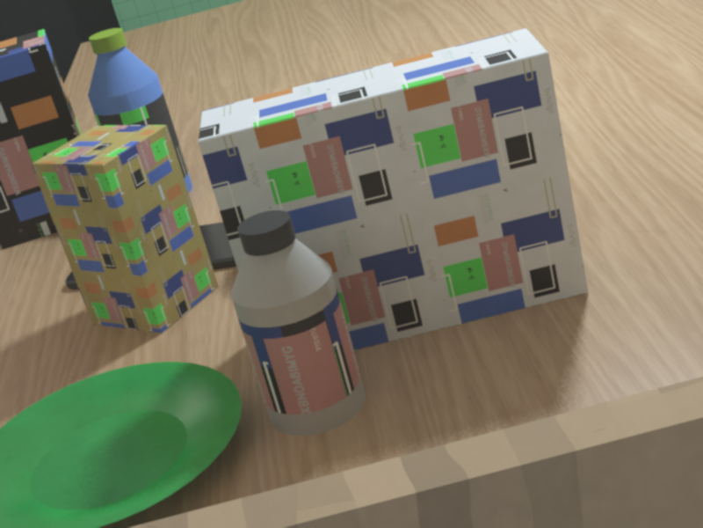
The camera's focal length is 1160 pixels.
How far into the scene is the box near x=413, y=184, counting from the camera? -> About 69.8 cm.
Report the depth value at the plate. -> Around 70.3 cm.
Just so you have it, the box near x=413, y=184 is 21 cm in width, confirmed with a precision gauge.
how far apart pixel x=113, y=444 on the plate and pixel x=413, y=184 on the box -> It comes to 24.1 cm.
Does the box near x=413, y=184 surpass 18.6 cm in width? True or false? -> true
